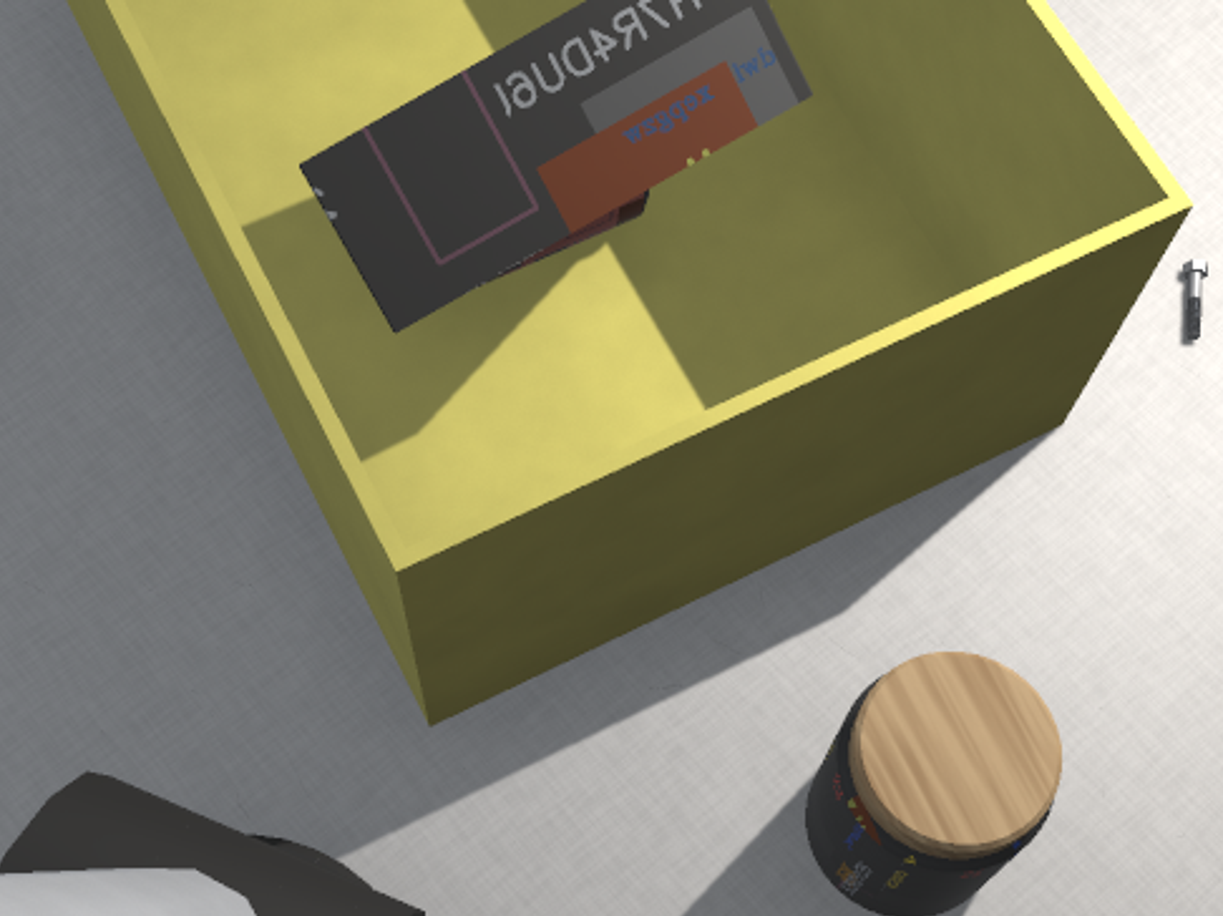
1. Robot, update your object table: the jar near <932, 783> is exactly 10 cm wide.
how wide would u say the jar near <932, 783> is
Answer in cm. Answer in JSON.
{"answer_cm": 10}
